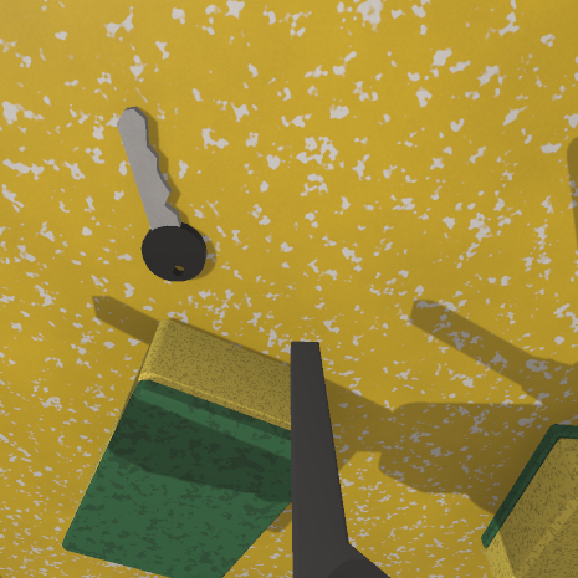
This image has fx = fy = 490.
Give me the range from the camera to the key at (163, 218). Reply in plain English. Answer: Close to 145 millimetres.
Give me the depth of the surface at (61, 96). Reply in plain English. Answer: About 129 millimetres.
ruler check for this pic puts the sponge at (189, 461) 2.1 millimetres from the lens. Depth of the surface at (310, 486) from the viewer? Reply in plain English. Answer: That's 80 millimetres.
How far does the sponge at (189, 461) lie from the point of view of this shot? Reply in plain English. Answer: About 156 millimetres, going by the photo. Is 2.1 millimetres a typo?
